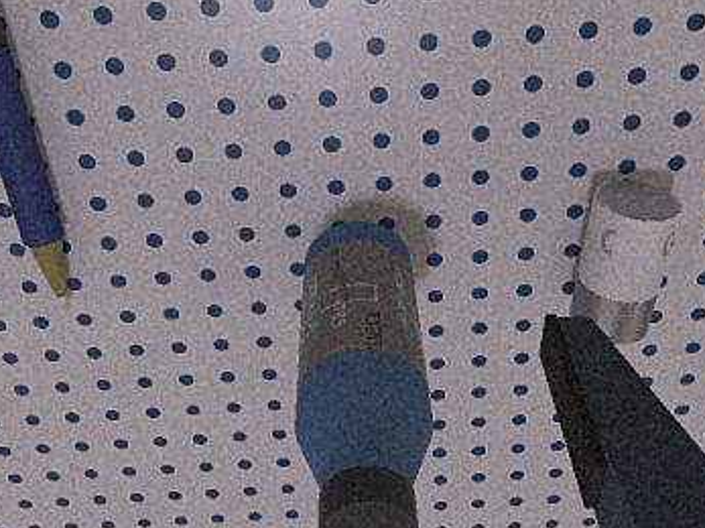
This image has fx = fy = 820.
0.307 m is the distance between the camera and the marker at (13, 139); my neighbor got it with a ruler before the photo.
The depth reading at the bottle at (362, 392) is 0.269 m.
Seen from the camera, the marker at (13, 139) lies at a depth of 0.307 m.
